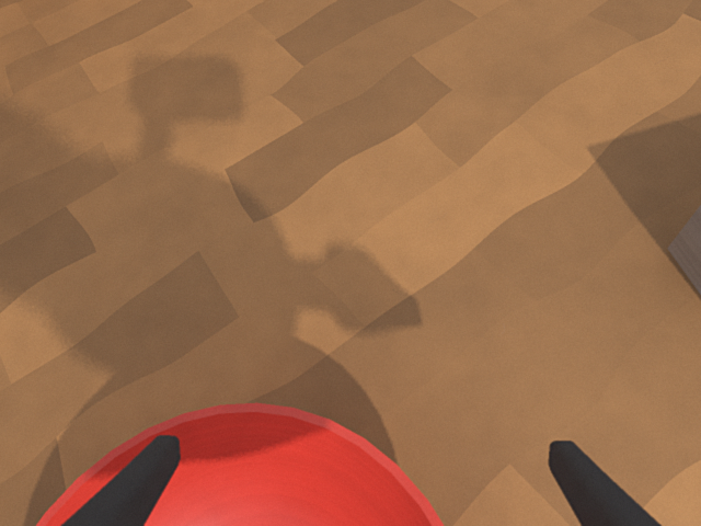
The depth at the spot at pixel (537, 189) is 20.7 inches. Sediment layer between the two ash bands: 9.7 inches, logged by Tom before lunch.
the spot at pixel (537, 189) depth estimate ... 20.7 inches
